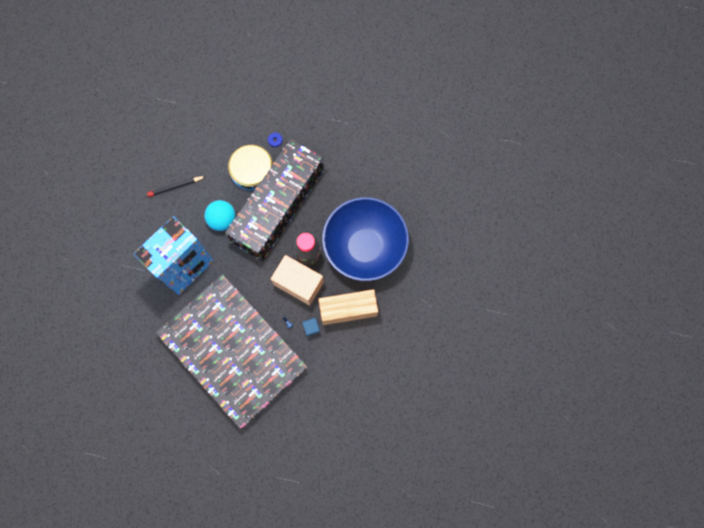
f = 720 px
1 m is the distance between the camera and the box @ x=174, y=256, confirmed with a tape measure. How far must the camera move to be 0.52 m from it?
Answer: 0.48 m
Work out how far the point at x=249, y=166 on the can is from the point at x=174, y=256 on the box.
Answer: 0.22 m
